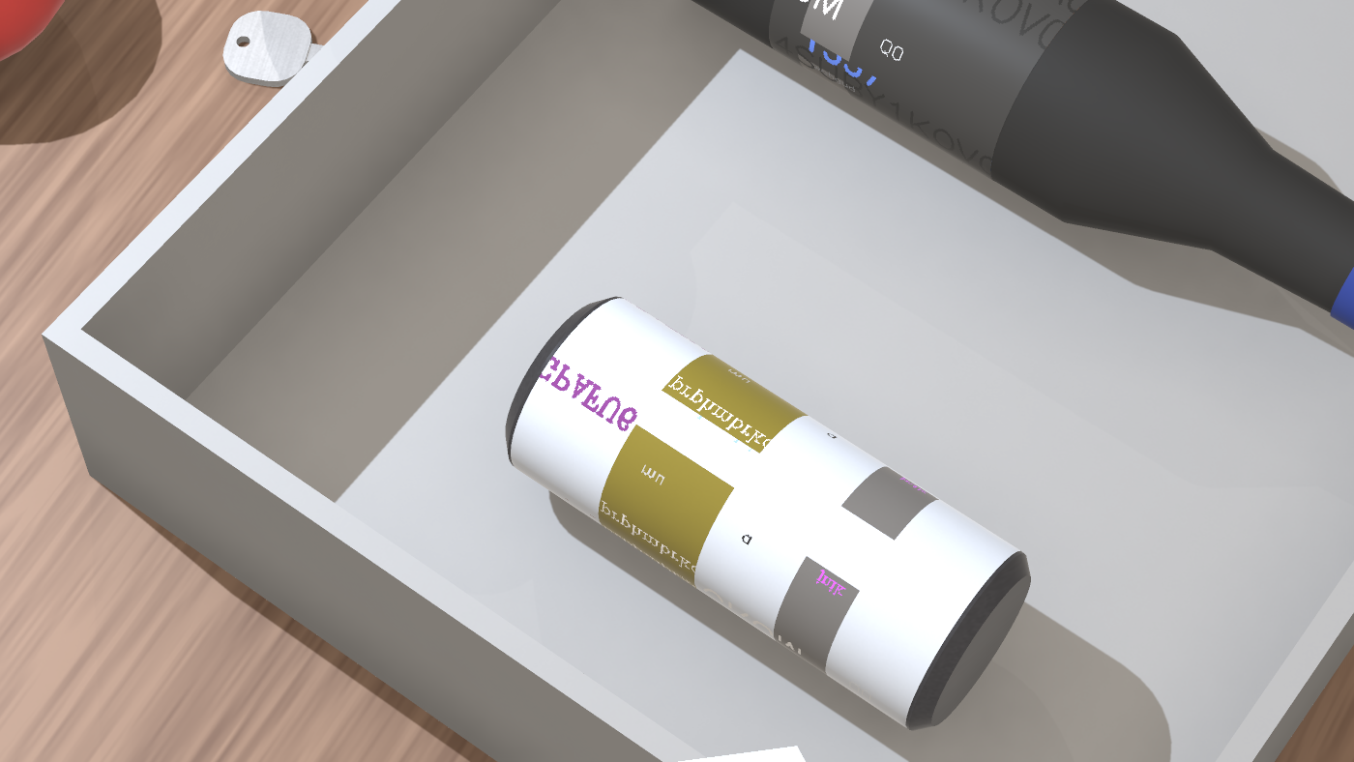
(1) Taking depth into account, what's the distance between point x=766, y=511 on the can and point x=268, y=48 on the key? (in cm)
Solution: 23.2 cm
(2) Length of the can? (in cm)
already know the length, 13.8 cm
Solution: 13.8 cm
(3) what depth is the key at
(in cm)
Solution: 86.1 cm
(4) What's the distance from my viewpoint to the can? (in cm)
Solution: 73.1 cm
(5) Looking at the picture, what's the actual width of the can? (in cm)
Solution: 5.2 cm
